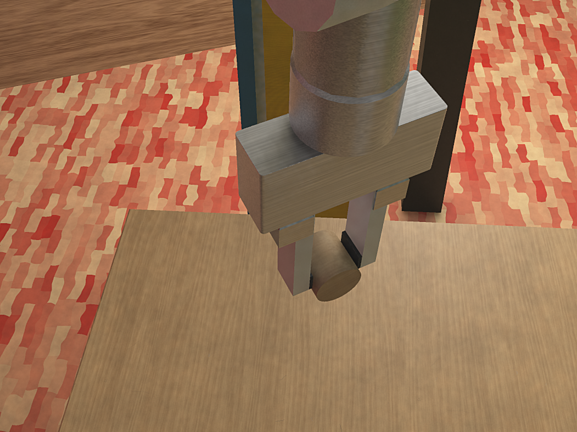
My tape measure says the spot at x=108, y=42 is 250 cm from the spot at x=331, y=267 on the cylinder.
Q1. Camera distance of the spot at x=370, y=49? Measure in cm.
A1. 34.6 cm.

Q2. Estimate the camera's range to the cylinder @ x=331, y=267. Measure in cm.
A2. 53.3 cm.

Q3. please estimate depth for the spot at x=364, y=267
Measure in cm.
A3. 80.5 cm.

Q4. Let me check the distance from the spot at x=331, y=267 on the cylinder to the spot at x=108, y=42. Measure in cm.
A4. 250 cm.

